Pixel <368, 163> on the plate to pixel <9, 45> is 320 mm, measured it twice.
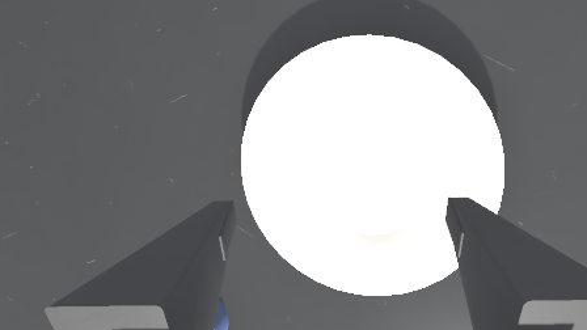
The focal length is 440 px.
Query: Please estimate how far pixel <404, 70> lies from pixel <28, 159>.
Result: 337 mm
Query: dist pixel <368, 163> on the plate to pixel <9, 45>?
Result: 320 mm
